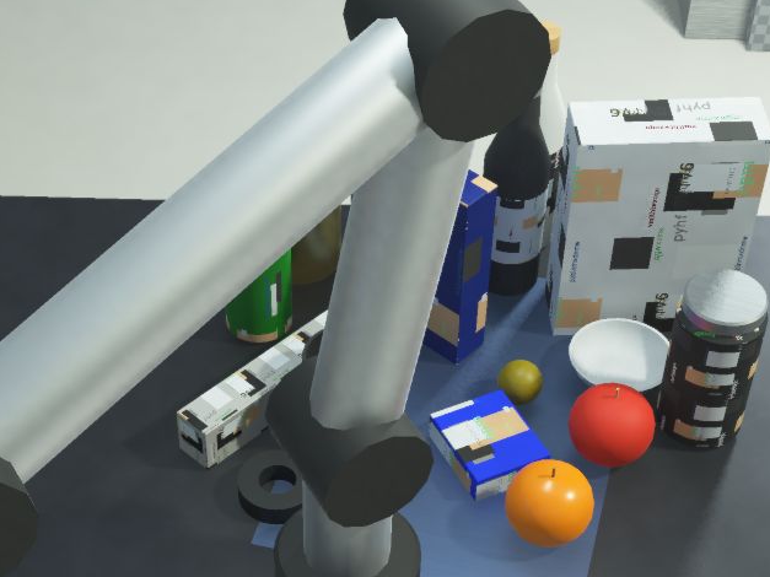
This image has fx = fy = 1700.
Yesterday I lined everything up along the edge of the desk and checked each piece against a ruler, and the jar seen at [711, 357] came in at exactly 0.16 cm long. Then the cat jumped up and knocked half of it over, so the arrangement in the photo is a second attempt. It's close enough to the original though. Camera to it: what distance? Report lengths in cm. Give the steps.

0.16 cm can't be right, so I'll go by the picture.
True size ~ 15.7 cm
Edge pixels: (689, 444), (733, 270)
Size in pixels = sqrt((733 - 689)**2 + (444 - 270)**2) = 179 px
Distance = focal length * true size / size in pixels = 1700 * 15.7 / 179 = 149.1 cm
